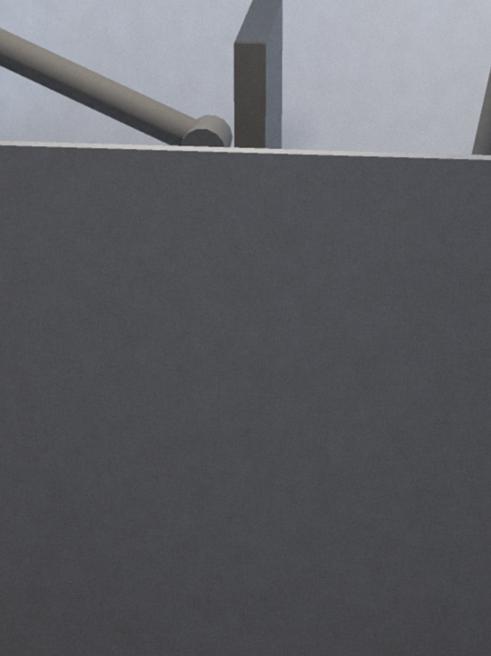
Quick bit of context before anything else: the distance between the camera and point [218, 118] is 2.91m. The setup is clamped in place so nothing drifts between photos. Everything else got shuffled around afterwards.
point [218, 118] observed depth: 2.91m
